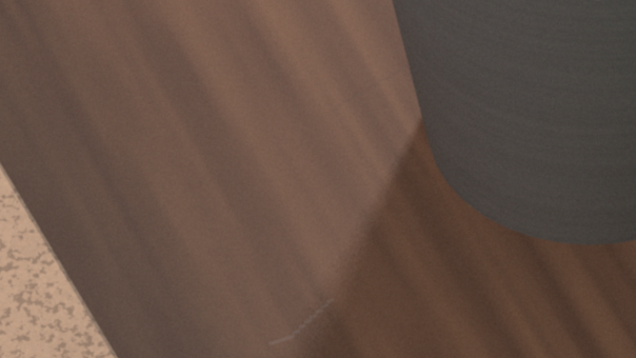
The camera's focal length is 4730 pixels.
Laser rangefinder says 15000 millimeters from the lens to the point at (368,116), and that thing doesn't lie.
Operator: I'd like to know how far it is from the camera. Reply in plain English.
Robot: Roughly 905 millimeters. The 15000 millimeters figure must have the wrong number or unit.
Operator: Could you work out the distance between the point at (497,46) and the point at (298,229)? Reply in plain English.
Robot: Approximately 70 millimeters.
